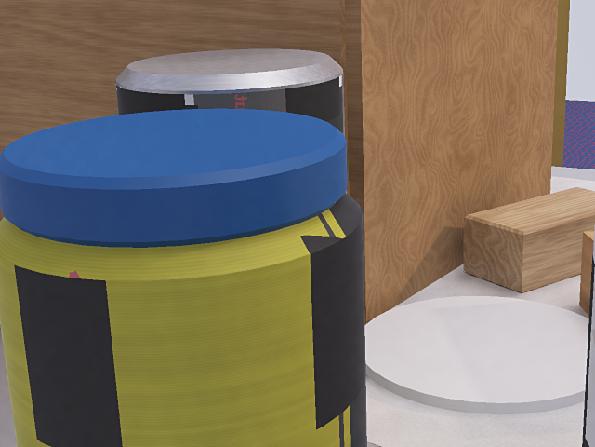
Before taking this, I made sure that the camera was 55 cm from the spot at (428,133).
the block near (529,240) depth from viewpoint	55 cm
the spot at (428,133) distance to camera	55 cm
